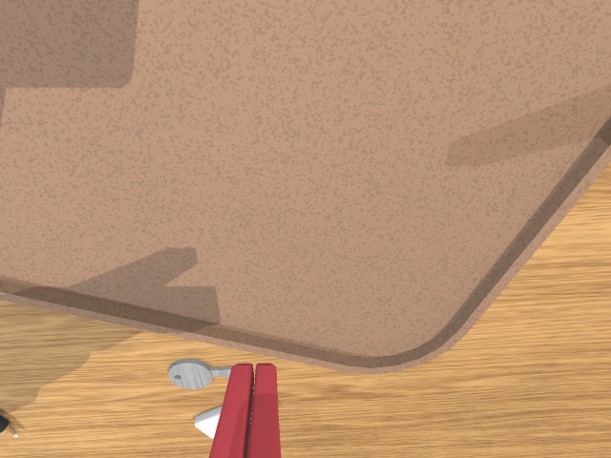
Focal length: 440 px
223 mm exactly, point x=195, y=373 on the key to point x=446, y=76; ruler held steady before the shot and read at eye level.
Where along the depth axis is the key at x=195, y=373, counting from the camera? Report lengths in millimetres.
approx. 278 mm
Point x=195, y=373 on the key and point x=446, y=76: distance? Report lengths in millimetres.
223 mm
